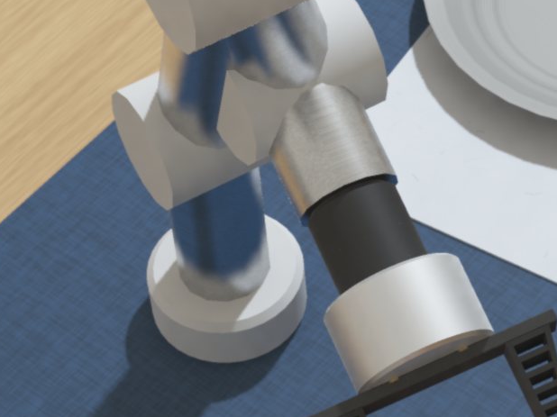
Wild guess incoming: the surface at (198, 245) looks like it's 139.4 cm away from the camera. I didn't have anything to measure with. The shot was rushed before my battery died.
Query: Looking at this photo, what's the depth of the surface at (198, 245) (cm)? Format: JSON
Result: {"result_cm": 116.8}
